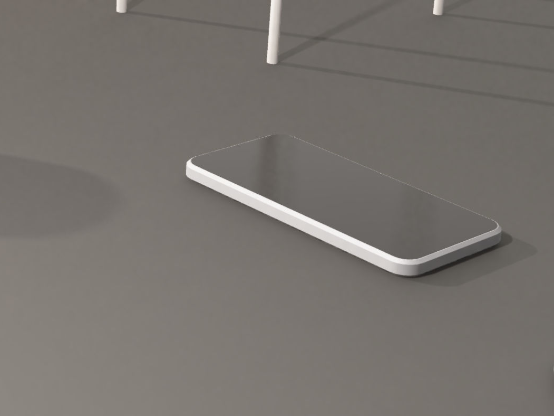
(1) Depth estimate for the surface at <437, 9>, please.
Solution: 107.8 centimetres
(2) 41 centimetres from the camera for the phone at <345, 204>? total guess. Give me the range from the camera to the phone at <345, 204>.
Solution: 75.8 centimetres
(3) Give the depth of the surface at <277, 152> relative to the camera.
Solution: 81.1 centimetres
